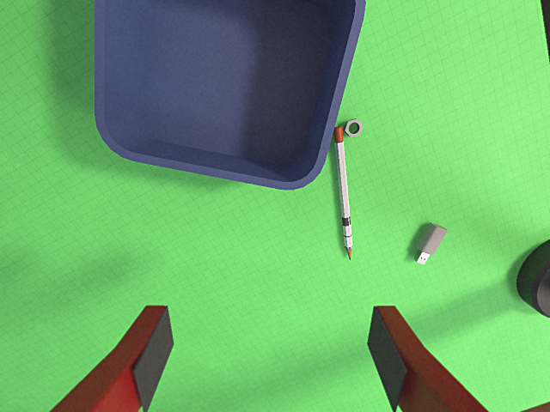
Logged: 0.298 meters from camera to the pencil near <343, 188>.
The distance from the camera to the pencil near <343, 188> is 0.298 meters.
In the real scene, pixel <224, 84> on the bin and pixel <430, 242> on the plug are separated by 0.277 meters, point to point.
